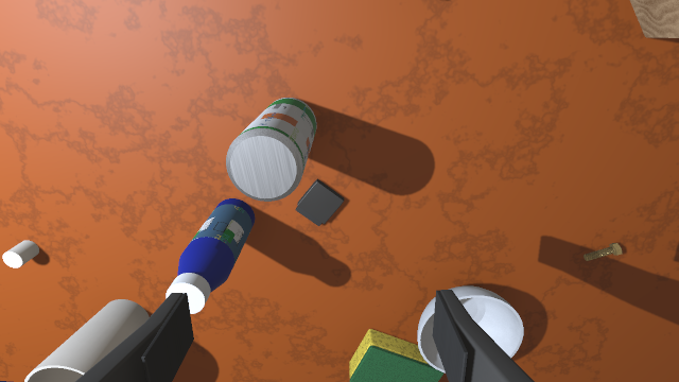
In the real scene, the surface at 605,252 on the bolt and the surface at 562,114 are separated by 0.169 m, point to point.
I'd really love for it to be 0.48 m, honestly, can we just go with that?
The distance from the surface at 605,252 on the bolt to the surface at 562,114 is 0.169 m.
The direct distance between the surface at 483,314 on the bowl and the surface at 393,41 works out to 0.333 m.
